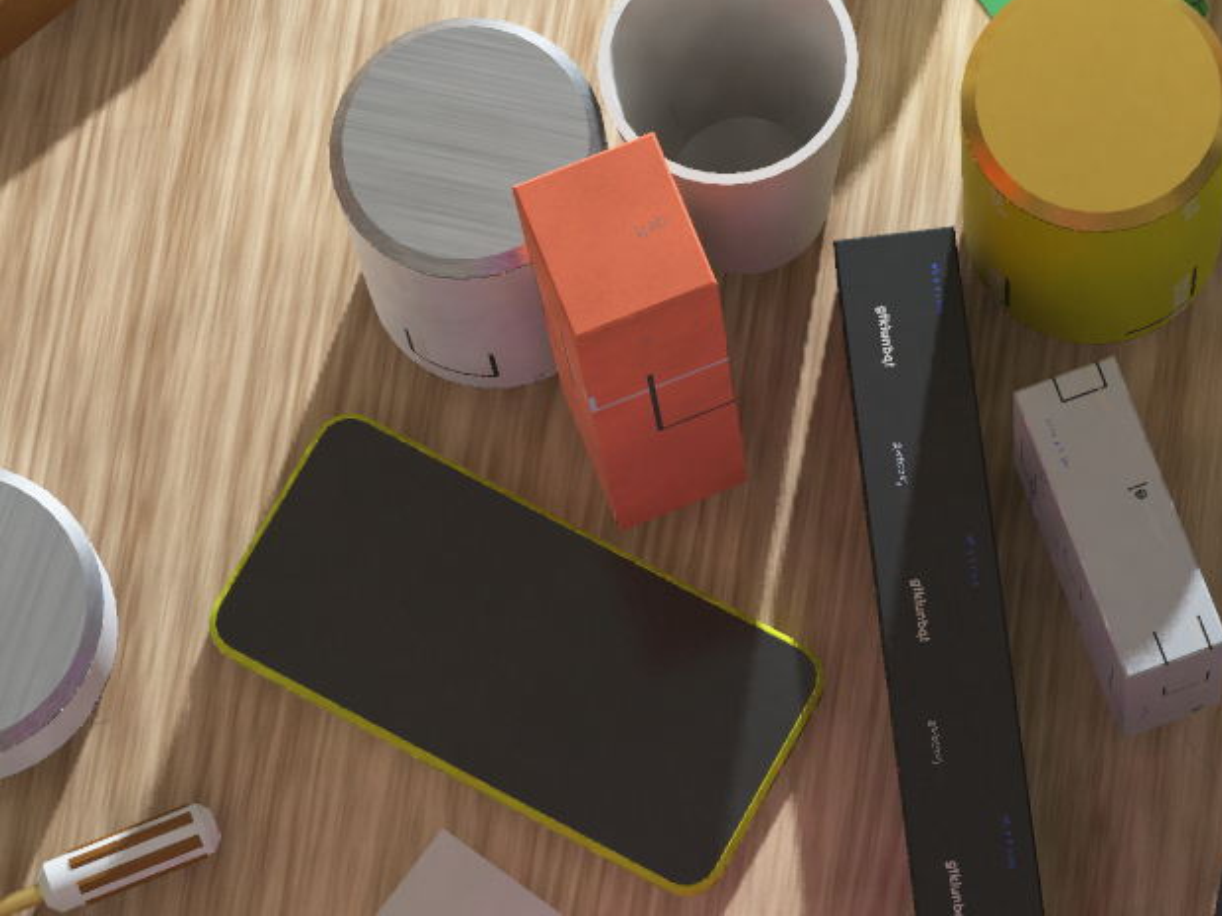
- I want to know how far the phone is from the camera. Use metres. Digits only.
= 1.61
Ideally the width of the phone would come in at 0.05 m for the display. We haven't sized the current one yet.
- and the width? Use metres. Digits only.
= 0.08
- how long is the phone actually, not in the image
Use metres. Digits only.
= 0.16
